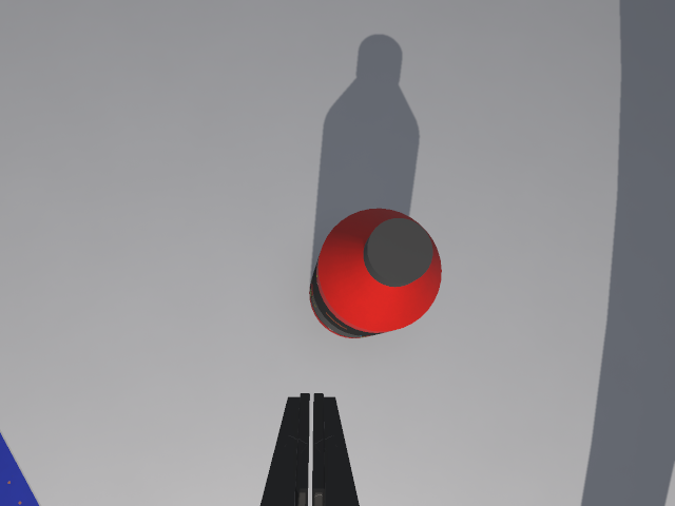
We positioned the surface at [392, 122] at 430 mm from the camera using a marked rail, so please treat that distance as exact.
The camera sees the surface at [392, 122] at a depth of 430 mm.
